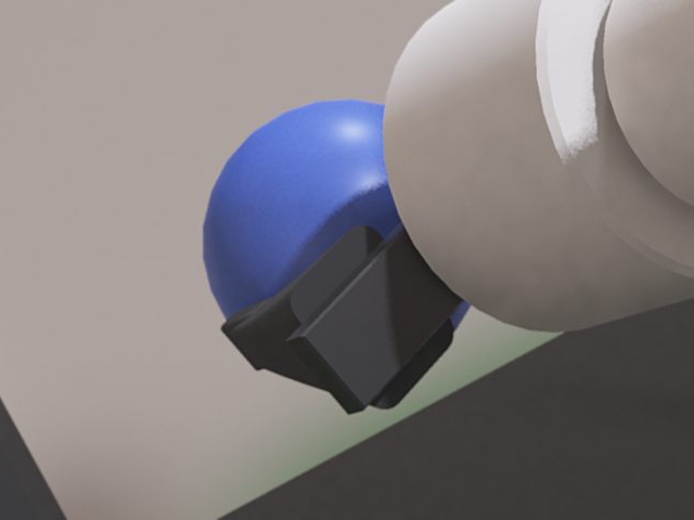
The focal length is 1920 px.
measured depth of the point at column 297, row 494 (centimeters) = 473.6
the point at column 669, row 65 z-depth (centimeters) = 26.1
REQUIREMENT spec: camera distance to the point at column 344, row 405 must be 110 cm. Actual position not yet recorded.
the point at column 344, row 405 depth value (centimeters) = 30.5
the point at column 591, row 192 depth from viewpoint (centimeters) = 27.2
